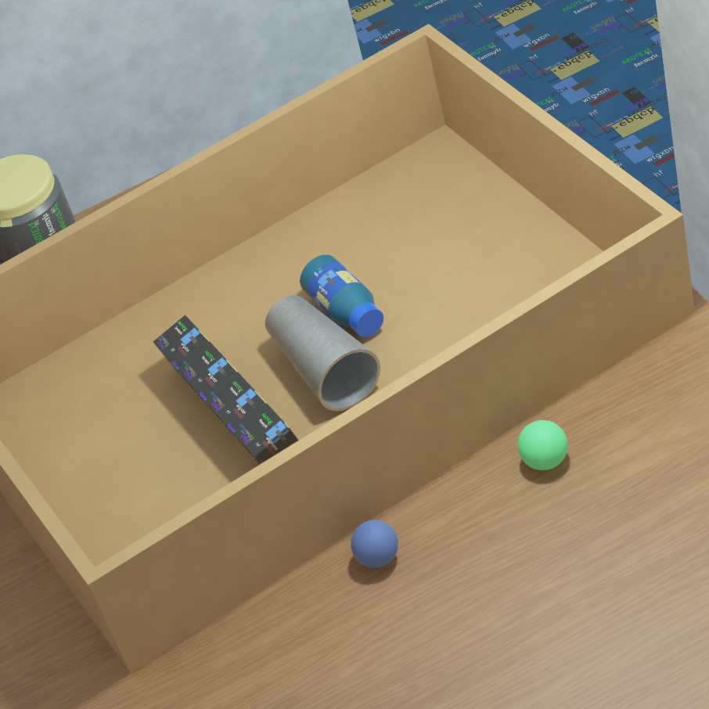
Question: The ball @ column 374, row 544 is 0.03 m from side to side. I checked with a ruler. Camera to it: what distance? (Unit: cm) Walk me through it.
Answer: True span ≈ 3.0 cm (your figure)
Opposite edges: (350, 544), (397, 544)
Span in the image = 397 − 350 = 47 px
Focal length ≈ 2010 px
Depth = focal length × true span / span in the image = 2010 × 3.0 / 47 = 128.3 cm
